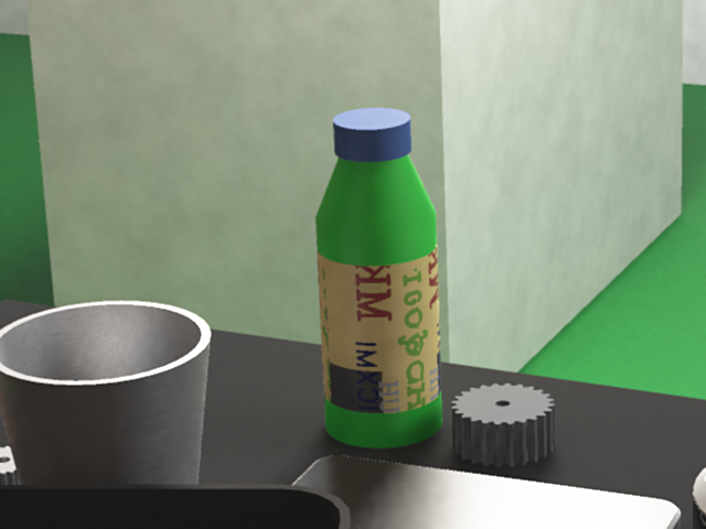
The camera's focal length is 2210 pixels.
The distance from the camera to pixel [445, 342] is 235.1 centimetres.
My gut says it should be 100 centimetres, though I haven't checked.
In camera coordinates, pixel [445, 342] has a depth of 235.1 centimetres.
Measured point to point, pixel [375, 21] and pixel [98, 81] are 35.3 centimetres apart.
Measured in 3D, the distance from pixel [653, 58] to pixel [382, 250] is 206.9 centimetres.
